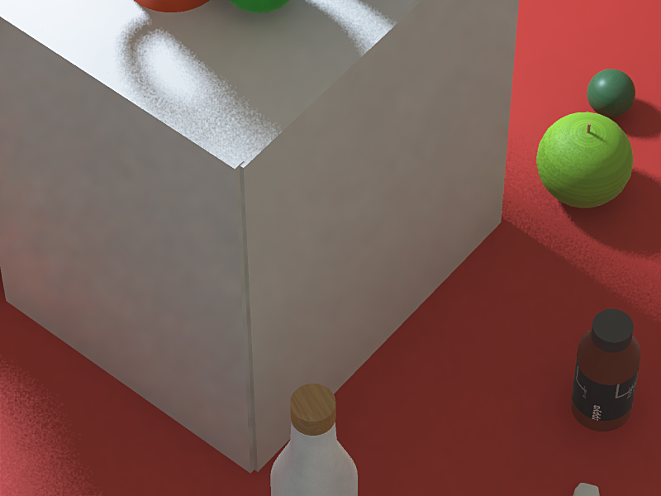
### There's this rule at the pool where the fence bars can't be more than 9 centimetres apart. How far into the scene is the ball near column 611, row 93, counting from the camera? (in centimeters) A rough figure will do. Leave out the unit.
215

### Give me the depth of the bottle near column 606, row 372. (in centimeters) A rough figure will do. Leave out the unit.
194

